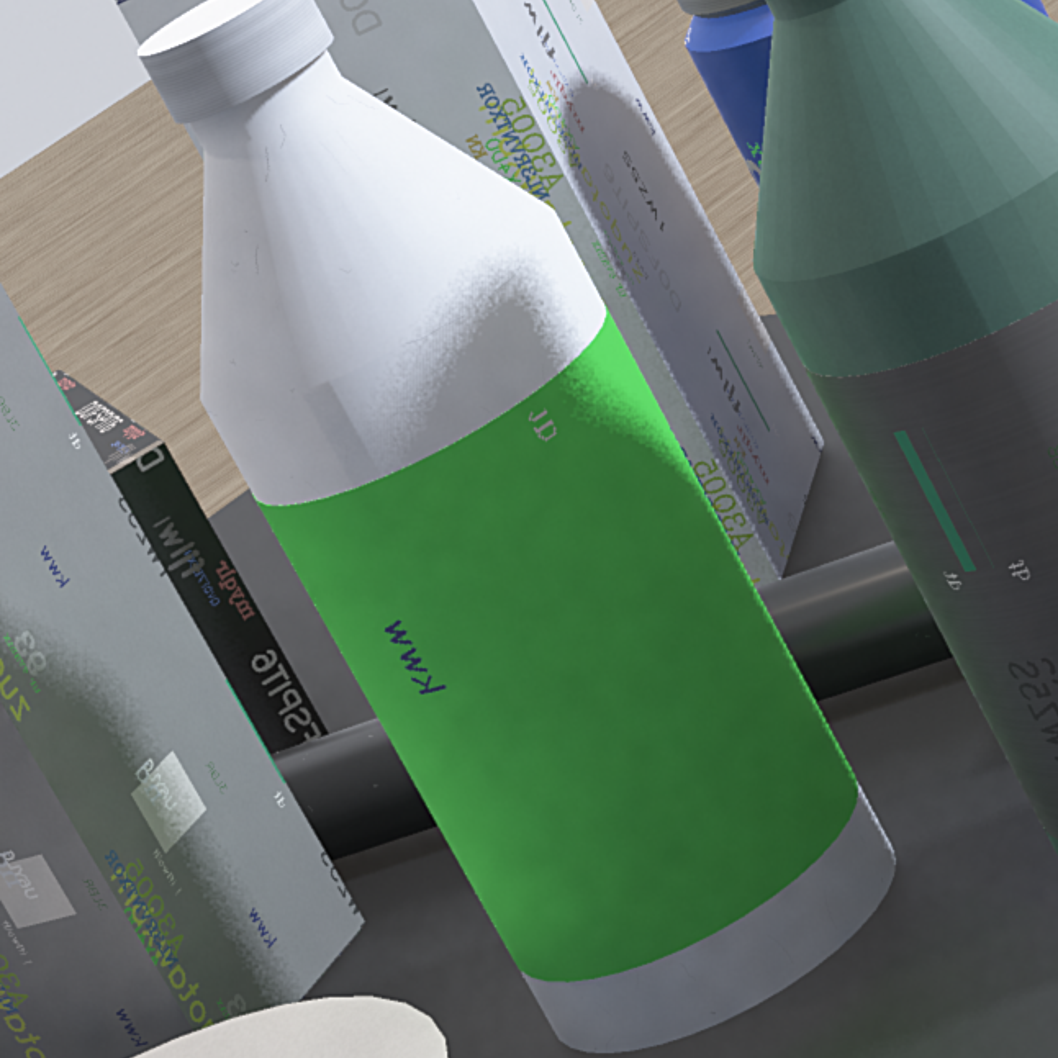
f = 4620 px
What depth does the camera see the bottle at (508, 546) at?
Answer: ~75.9 cm.
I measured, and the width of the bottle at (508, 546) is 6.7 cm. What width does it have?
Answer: 6.7 cm.
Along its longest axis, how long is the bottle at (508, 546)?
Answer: ~19.3 cm.
